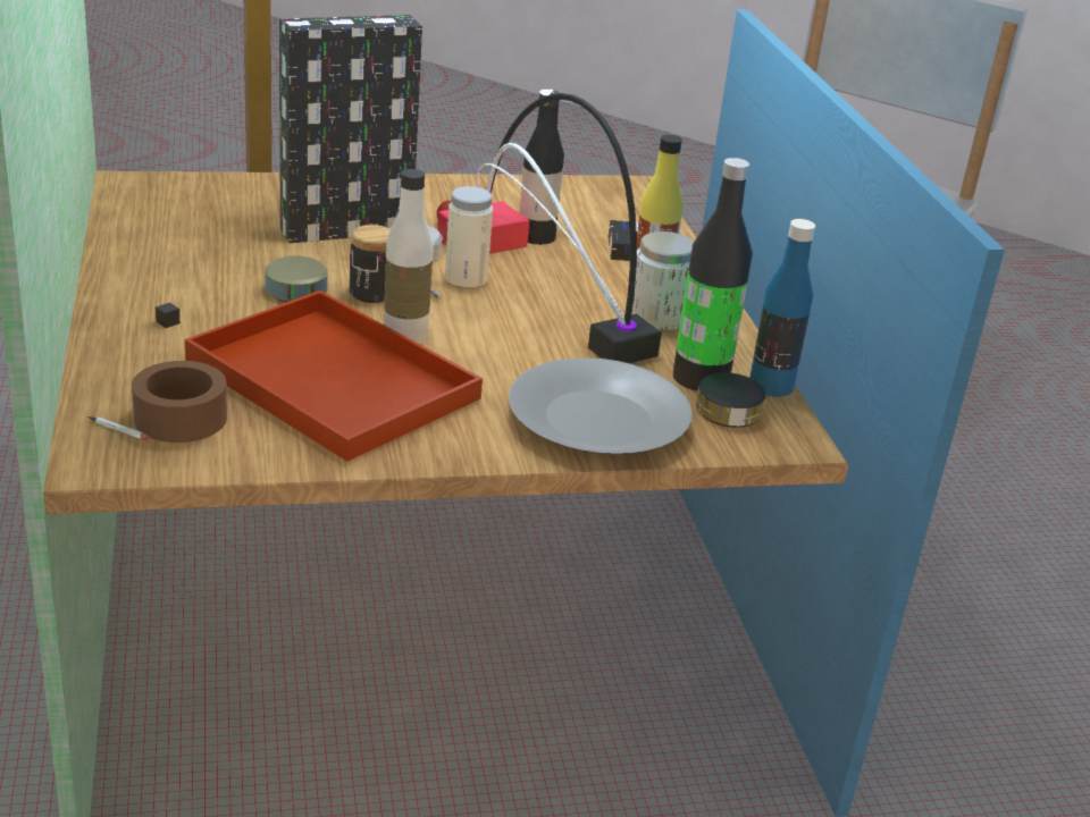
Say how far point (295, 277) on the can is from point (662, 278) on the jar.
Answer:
50 centimetres
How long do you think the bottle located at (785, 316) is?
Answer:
24 centimetres
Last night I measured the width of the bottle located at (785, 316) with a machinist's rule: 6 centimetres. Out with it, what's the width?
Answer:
6 centimetres
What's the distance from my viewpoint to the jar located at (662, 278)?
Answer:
203 centimetres
